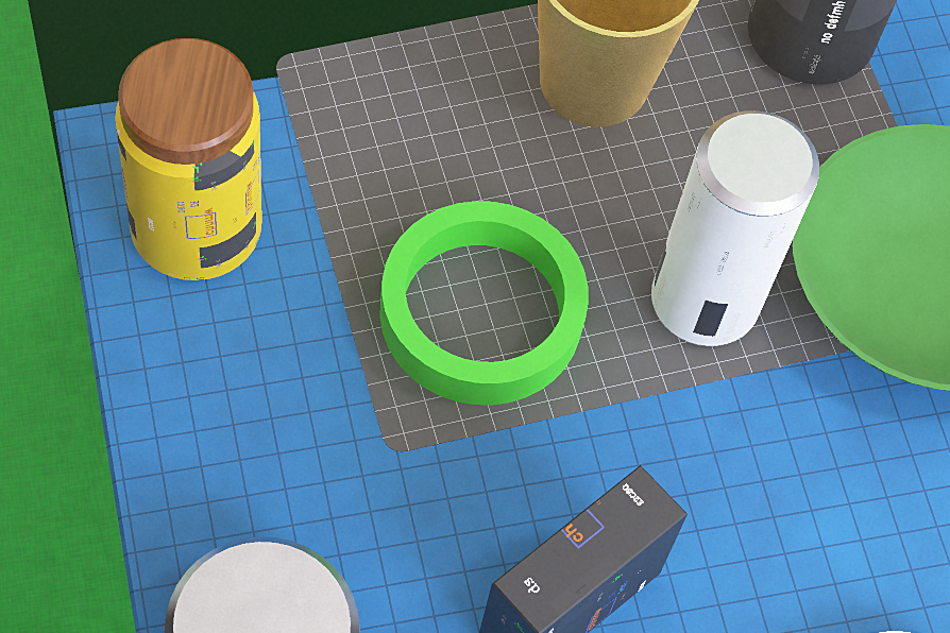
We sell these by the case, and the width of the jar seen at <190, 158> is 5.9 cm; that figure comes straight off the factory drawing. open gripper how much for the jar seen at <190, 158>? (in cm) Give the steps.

Physical size = 5.9 cm (from the question)
There's nothing to calculate: the width is 5.9 cm.
